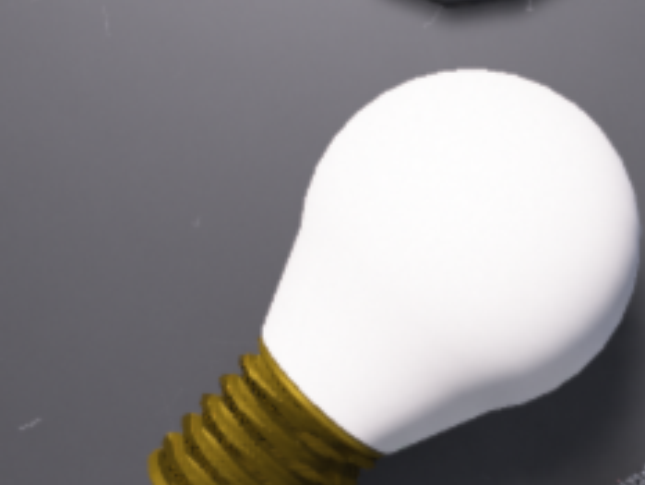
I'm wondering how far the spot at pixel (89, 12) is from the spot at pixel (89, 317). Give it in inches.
2 inches
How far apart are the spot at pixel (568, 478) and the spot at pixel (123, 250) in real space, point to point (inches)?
3.3 inches
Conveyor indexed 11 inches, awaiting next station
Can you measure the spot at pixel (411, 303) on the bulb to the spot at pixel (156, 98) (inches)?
2.8 inches
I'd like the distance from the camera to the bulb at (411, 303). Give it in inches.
6.3 inches
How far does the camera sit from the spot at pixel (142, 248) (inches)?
8.4 inches
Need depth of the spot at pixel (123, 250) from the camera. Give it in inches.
8.5 inches
